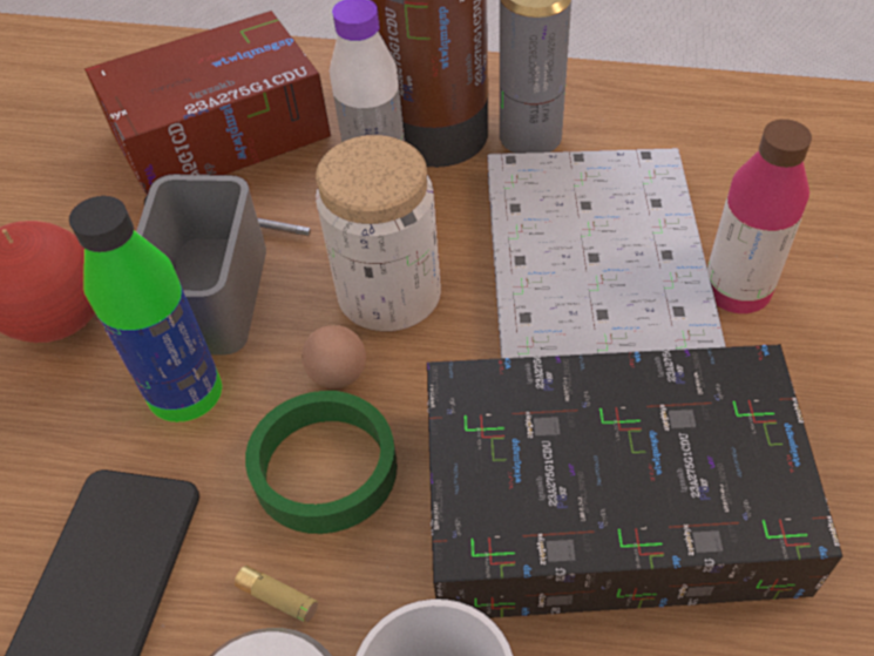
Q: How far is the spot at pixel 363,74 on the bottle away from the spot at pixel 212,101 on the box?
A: Approximately 139 millimetres.
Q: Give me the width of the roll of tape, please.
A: Approximately 92 millimetres.
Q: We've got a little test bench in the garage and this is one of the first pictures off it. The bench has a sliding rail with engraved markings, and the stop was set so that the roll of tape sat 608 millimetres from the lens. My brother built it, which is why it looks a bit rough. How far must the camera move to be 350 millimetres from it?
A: 258 millimetres.
